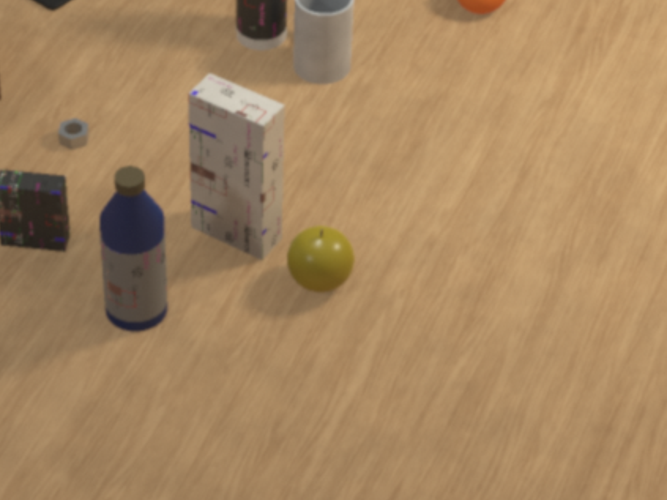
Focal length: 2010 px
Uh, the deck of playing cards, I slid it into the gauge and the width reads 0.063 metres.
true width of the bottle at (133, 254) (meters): 0.06
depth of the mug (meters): 2.3
